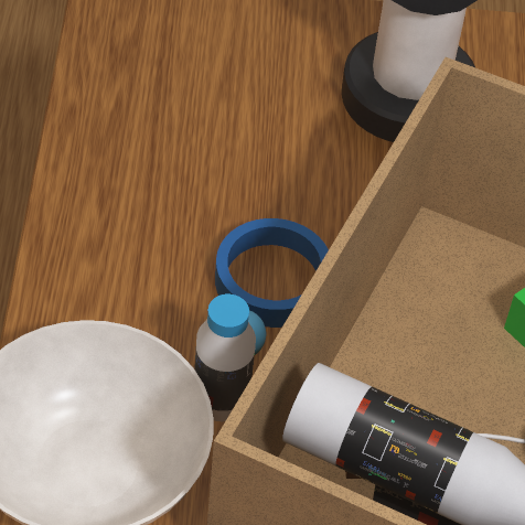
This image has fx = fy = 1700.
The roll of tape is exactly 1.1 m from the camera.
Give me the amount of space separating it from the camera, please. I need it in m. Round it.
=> 1.1 m
